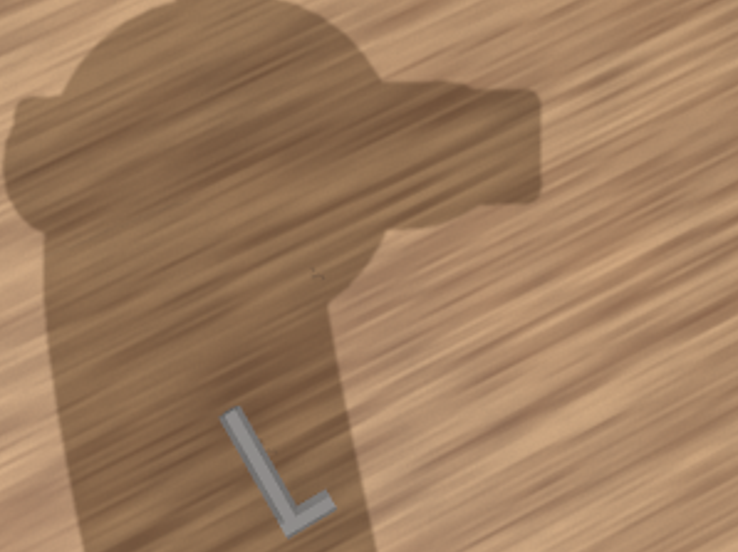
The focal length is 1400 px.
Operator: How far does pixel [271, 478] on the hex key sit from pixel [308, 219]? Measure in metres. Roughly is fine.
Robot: ~0.07 m
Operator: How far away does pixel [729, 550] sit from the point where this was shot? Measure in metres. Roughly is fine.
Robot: ~0.41 m
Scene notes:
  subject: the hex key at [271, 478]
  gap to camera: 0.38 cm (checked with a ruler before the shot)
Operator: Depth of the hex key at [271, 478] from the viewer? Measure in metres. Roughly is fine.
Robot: I think there's been a mix-up: it looks like 0.38 m, not 0.38 cm.
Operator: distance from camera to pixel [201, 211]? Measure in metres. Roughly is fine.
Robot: ~0.38 m
